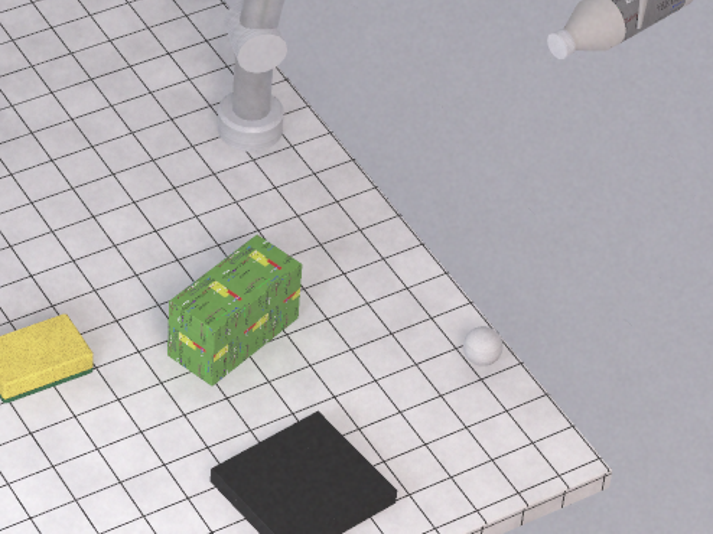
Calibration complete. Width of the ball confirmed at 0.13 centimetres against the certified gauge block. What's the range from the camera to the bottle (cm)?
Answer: 334 centimetres.
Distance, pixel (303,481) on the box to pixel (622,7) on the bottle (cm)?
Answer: 69 centimetres.
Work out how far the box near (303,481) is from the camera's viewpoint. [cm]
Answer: 296 centimetres.
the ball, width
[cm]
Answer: 0.13 centimetres can't be right. It looks like about 4 centimetres.
